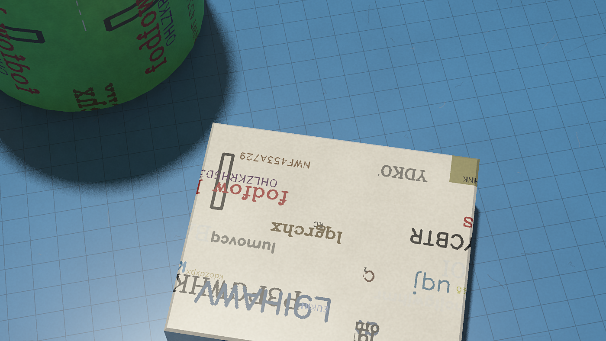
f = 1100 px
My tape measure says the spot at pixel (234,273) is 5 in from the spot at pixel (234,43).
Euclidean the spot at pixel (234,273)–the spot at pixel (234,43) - 5 in.
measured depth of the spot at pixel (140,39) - 17 in.
